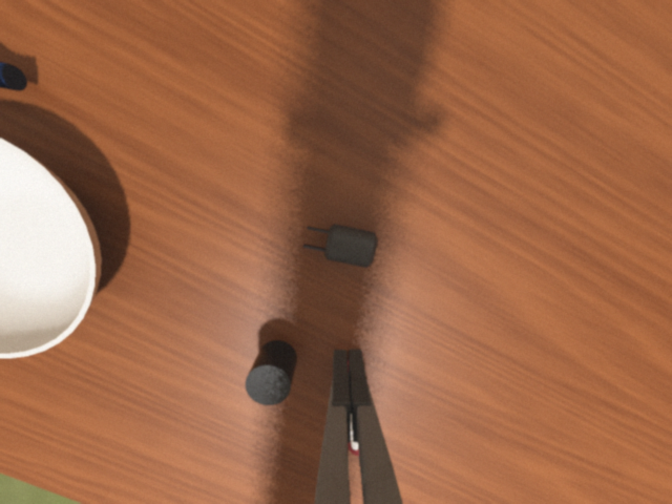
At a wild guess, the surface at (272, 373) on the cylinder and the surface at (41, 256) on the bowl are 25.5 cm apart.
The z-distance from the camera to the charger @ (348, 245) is 17.1 cm.
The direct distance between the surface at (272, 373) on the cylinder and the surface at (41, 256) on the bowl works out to 18.4 cm.
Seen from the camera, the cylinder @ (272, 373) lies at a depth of 17.5 cm.
